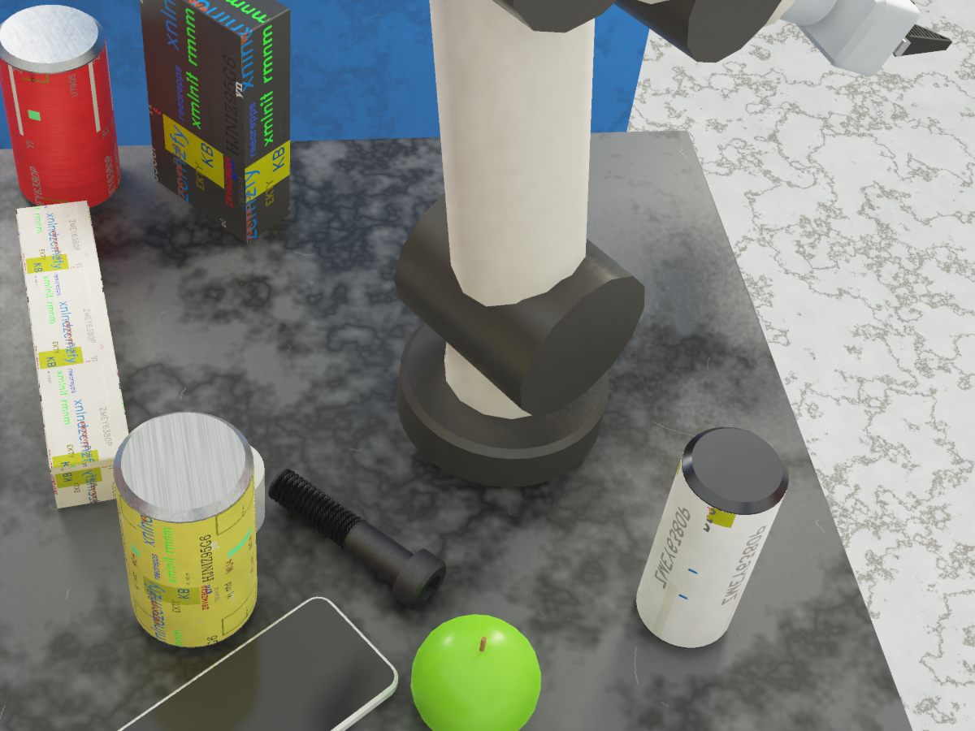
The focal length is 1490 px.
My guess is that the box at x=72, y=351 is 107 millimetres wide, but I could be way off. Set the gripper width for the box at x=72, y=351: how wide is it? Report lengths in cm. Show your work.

Distance ≈ 85.2 cm
Opposite edges: (35, 358), (113, 348)
Apparent span = sqrt((113 - 35)^2 + (358 - 348)^2) = 79 px
Physical span = distance * apparent span / focal length = 85.2 * 79 / 1490 = 4.5 cm
